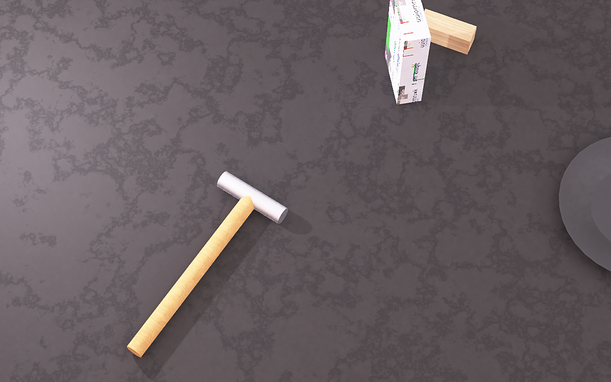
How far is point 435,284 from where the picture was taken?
159 cm
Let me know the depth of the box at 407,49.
159 cm
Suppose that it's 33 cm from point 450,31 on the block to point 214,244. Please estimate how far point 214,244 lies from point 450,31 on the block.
33 cm
